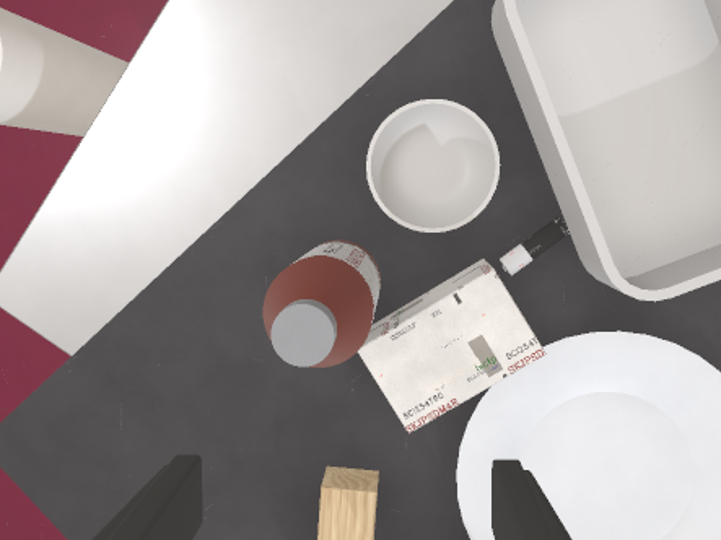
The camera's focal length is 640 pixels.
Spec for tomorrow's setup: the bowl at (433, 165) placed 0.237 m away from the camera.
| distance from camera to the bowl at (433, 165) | 0.446 m |
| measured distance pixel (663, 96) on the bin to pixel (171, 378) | 0.404 m |
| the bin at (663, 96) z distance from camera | 0.43 m |
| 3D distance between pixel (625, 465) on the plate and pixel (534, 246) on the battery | 0.173 m |
